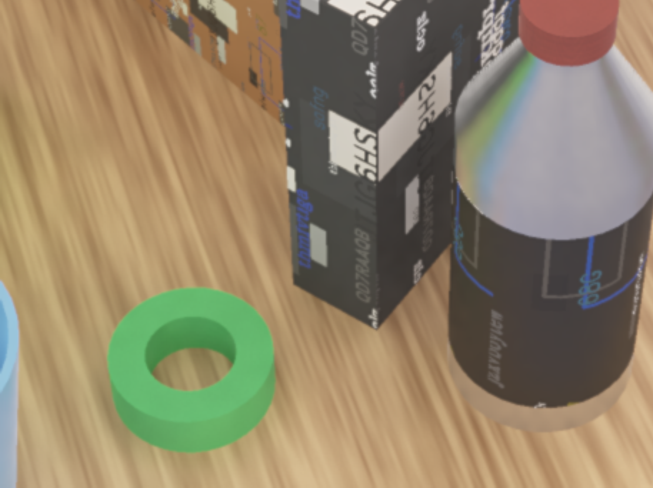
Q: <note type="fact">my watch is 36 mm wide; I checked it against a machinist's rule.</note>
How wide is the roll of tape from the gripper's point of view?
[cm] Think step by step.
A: Depth ≈ 81.6 cm
Edge pixels: (110, 379), (274, 360)
Size in the image = √((274 − 110)² + (379 − 360)²) = 165 px
Focal length ≈ 2350 px
Real size = depth × size in the image / focal length = 81.6 × 165 / 2350 = 5.7 cm
